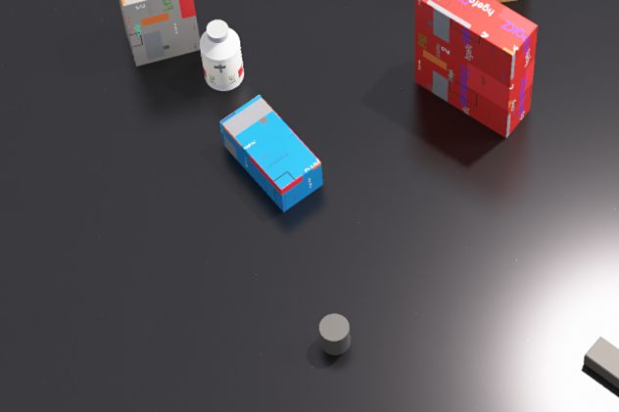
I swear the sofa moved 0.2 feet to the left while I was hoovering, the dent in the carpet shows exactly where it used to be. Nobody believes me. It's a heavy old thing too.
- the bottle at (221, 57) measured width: 0.2 feet
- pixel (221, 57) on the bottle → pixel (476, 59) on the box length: 1.2 feet
